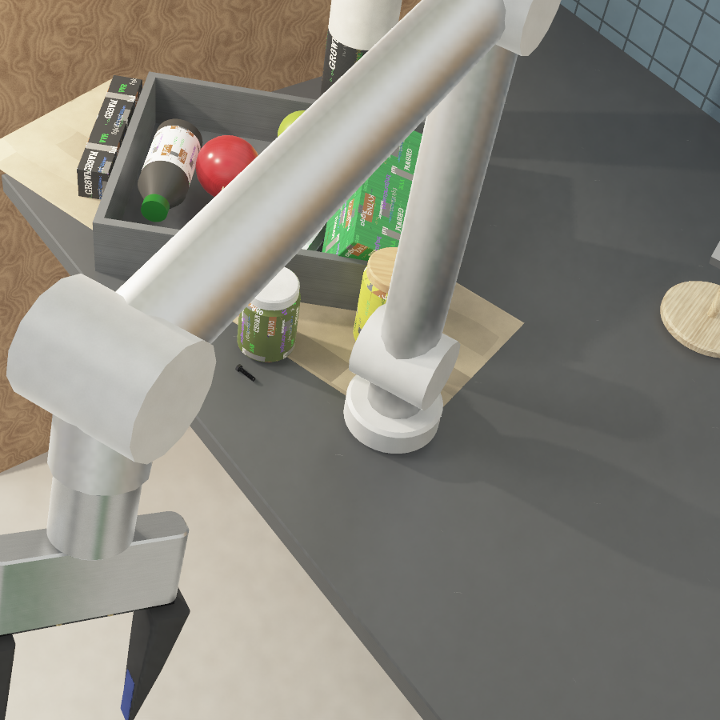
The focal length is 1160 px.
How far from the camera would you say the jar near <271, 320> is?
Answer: 1.24 m
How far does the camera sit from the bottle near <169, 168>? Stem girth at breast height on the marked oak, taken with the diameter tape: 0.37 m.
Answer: 1.34 m
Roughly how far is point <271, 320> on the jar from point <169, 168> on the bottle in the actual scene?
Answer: 0.24 m
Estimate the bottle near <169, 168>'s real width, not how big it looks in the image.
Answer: 0.06 m
